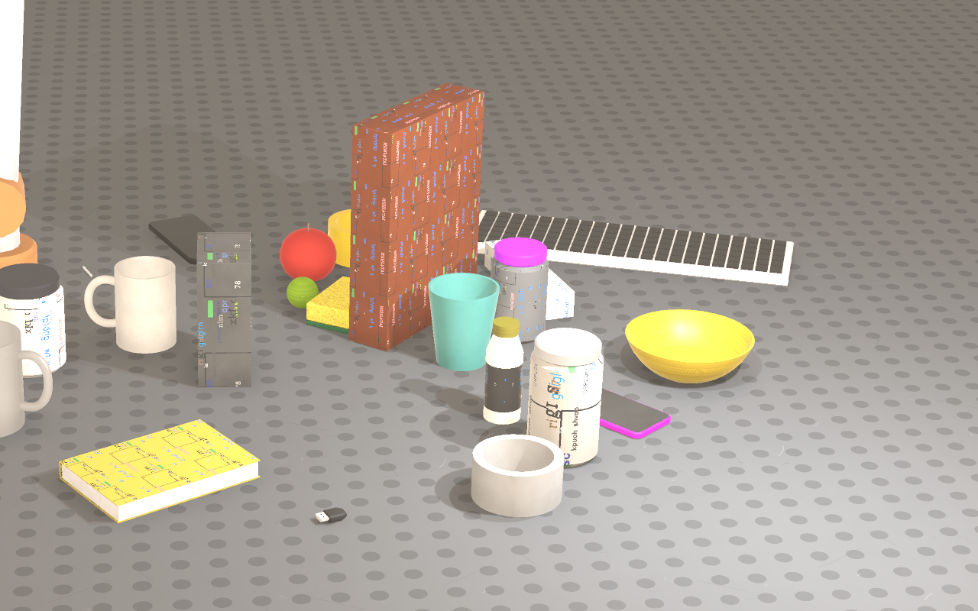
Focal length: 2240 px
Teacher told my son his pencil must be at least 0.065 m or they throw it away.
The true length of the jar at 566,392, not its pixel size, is 0.13 m.
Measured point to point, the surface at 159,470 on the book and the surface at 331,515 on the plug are 0.2 m apart.
